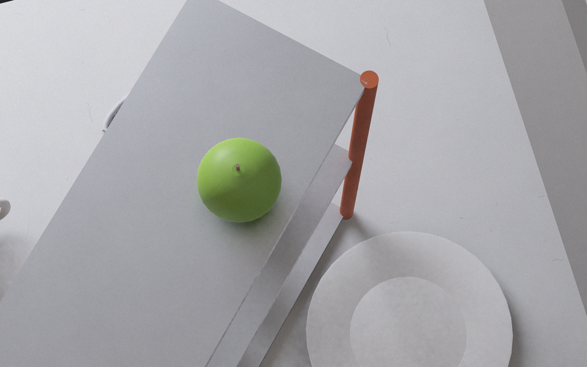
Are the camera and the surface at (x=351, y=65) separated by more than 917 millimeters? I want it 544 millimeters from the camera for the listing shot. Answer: yes
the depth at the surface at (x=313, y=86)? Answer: approx. 1073 millimeters
